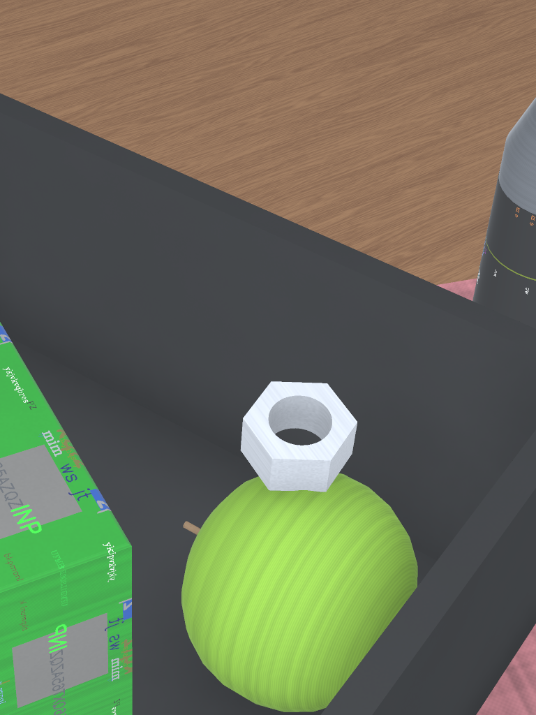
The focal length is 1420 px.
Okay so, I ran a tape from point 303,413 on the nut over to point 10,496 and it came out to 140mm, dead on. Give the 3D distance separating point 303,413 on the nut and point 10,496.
140mm

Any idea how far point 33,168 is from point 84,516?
224mm

